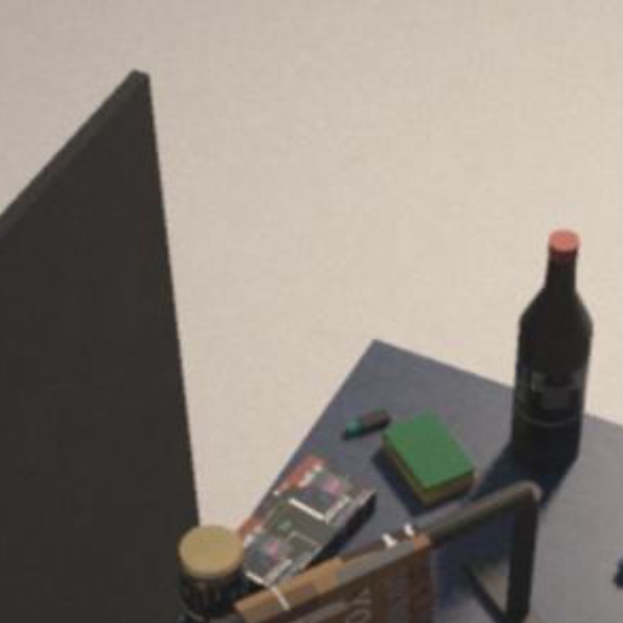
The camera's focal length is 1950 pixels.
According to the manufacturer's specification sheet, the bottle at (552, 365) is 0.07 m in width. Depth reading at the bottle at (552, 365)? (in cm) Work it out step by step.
Real span = 7.0 cm (as stated)
Edge pixels: (518, 349), (590, 354)
Apparent span = sqrt((590 - 518)**2 + (354 - 349)**2) = 72 px
Depth = focal length * real span / apparent span = 1950 * 7.0 / 72 = 189.6 cm
